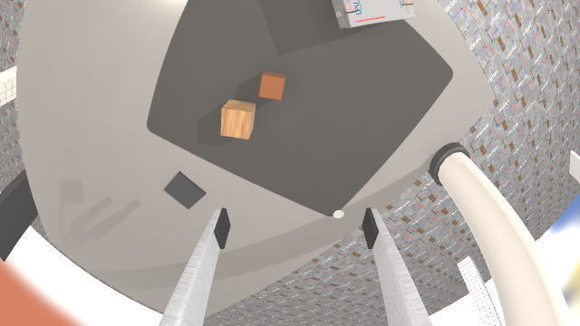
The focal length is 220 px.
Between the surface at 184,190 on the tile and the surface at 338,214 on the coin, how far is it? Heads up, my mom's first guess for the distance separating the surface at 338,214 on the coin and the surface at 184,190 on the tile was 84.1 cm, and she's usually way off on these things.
approx 30.5 cm
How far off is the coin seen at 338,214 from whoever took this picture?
Roughly 42.9 cm.
